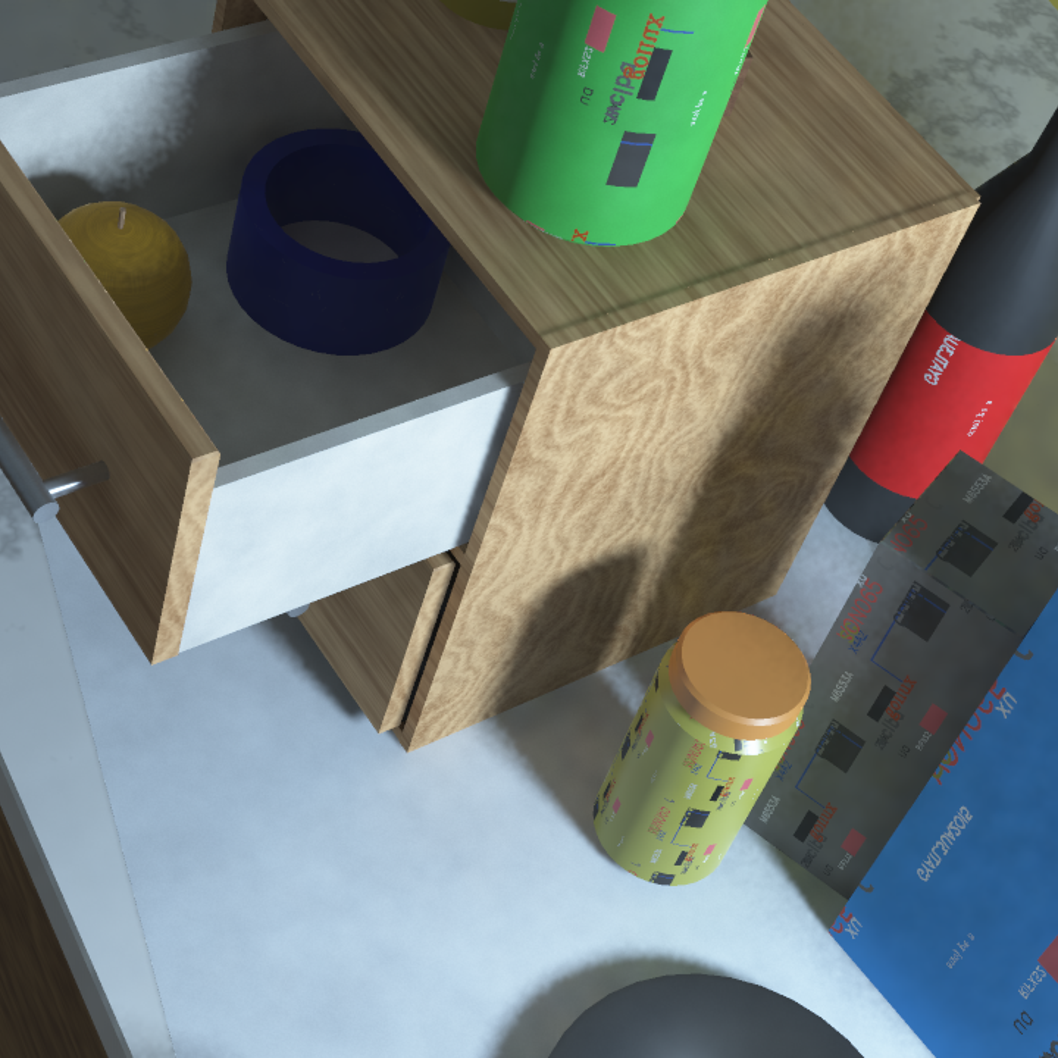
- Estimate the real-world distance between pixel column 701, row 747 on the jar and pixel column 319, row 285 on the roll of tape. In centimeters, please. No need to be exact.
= 26
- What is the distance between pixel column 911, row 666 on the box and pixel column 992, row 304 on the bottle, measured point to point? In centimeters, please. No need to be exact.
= 22
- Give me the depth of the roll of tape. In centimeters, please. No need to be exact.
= 101
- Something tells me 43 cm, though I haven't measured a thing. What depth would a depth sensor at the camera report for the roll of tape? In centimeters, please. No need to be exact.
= 101
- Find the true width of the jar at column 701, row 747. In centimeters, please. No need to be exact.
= 6
